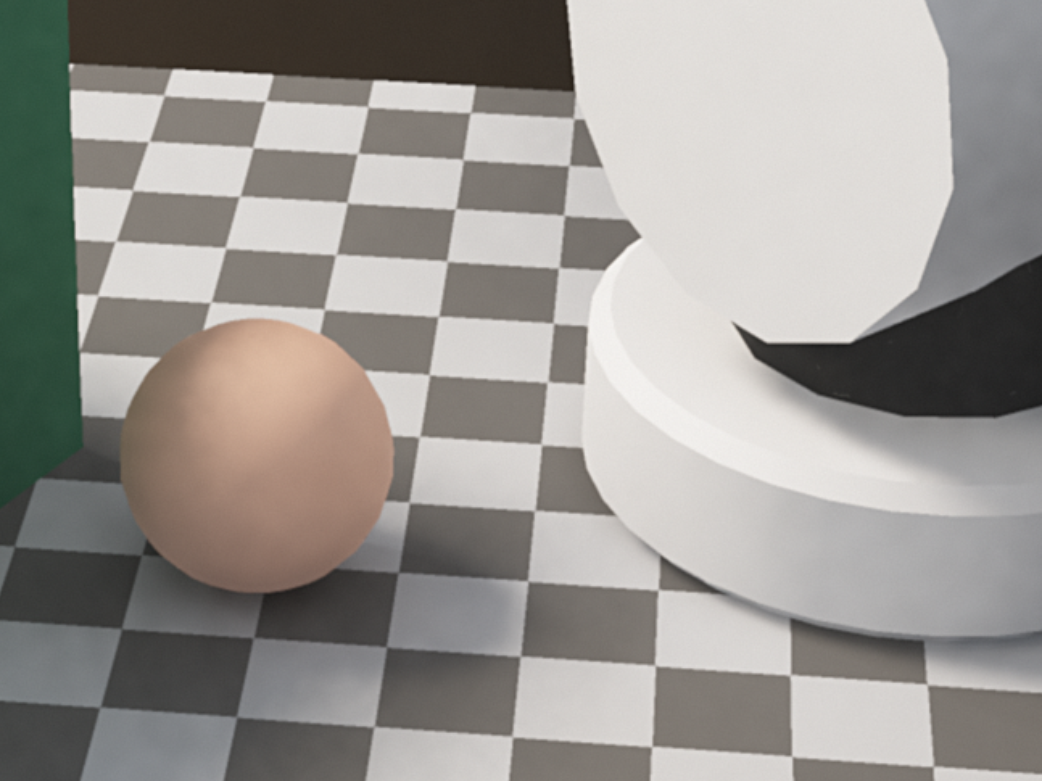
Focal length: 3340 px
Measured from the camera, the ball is 24 inches away.
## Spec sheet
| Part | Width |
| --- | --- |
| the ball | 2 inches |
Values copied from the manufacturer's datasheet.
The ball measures 2 inches across.
